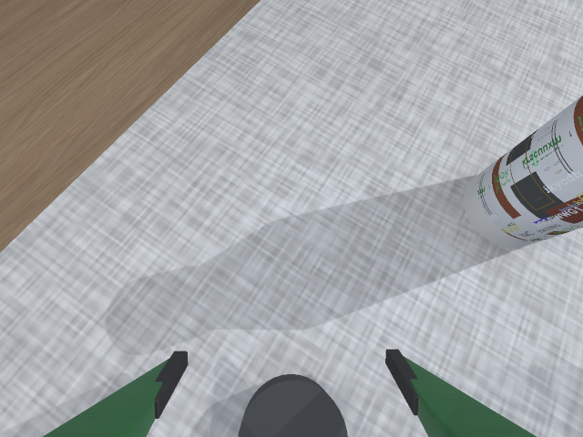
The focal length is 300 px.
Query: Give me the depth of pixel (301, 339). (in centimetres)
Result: Around 16.4 cm.
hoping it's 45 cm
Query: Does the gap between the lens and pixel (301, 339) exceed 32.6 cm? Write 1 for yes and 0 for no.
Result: 0
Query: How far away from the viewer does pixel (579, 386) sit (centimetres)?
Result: Maybe 16.4 cm.
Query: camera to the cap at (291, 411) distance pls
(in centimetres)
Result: Maybe 13.4 cm.
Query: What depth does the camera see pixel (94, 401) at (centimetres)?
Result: Close to 14.8 cm.
